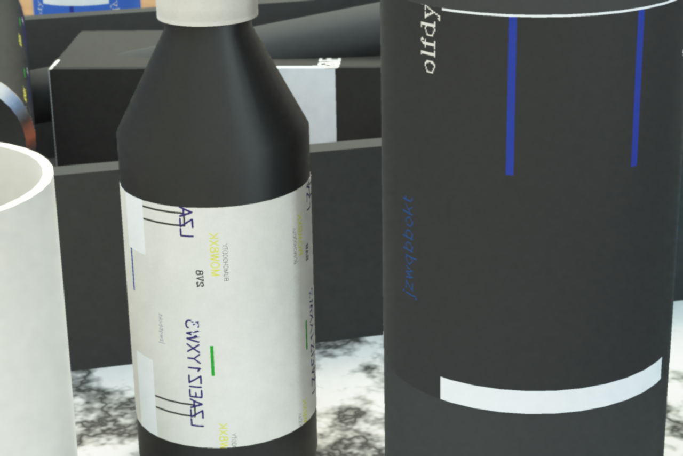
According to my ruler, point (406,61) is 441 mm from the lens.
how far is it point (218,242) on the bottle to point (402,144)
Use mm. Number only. 64
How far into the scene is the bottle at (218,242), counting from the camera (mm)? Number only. 470
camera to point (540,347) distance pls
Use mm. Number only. 449
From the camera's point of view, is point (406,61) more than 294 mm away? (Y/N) Y
